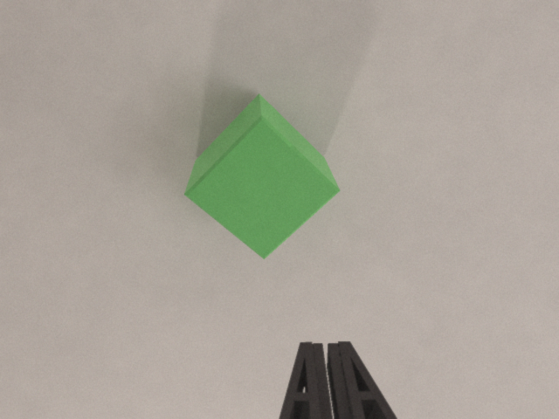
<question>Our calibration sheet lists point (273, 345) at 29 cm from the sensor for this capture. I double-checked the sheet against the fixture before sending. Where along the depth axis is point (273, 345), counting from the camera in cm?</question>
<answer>Point (273, 345) has a depth from the camera of 29 cm.</answer>
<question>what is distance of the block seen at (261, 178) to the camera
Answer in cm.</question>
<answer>The block seen at (261, 178) has a depth from the camera of 18.9 cm.</answer>
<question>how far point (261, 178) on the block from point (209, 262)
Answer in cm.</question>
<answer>The straight-line distance between point (261, 178) on the block and point (209, 262) is 9.1 cm.</answer>
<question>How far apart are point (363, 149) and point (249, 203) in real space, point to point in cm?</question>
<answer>The straight-line distance between point (363, 149) and point (249, 203) is 7.8 cm.</answer>
